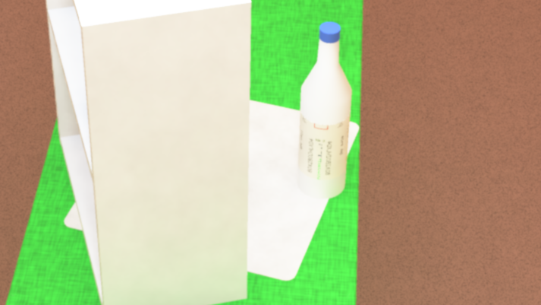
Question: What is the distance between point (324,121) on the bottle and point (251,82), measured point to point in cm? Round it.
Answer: 35 cm

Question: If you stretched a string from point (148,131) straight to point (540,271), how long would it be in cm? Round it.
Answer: 151 cm

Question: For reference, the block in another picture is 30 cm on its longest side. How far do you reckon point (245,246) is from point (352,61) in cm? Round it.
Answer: 62 cm

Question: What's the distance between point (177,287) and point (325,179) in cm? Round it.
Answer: 33 cm

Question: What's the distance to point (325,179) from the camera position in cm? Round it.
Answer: 224 cm

